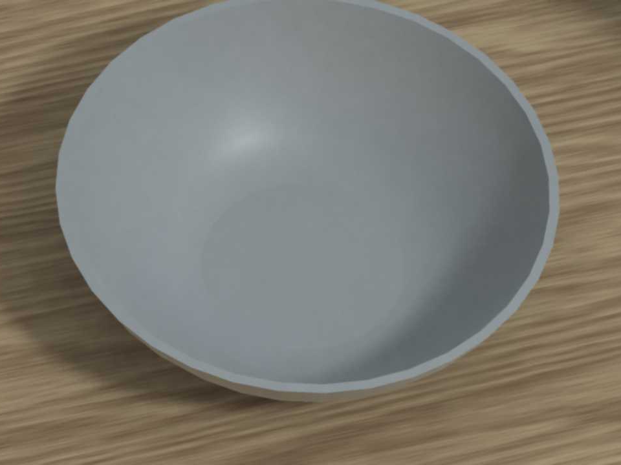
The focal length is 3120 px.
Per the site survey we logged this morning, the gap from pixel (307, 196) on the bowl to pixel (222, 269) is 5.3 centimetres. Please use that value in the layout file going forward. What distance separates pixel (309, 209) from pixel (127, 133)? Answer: 8.5 centimetres
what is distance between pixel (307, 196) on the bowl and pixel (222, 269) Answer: 5.3 centimetres
